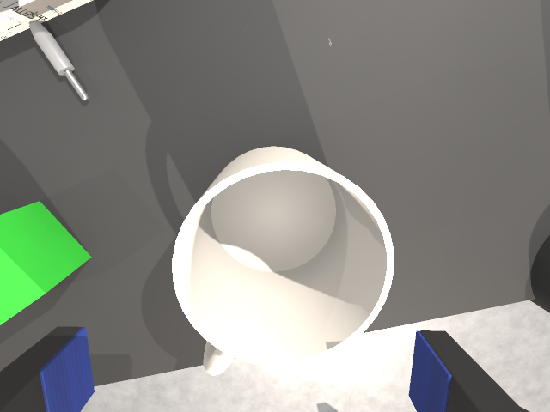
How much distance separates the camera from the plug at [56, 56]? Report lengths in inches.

6.9 in

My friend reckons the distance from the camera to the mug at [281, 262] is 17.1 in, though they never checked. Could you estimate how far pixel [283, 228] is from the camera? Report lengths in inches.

8.4 in

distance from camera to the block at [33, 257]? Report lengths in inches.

6.9 in

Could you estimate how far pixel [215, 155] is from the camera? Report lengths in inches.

8 in

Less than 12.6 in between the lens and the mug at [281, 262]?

yep

